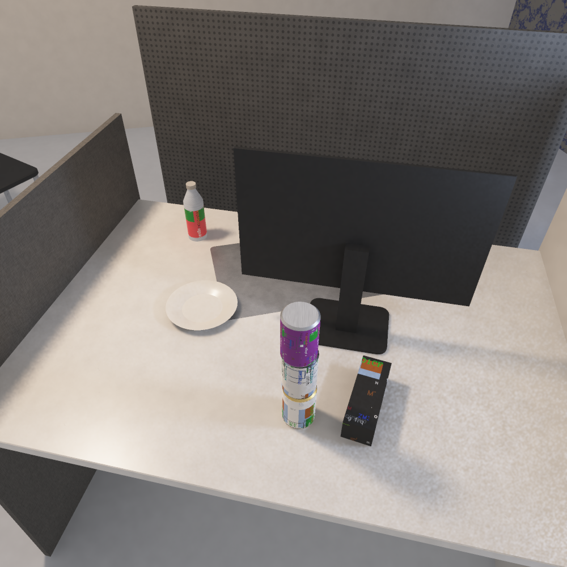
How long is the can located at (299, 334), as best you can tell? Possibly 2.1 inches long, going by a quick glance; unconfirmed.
4.9 inches
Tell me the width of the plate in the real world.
7.7 inches
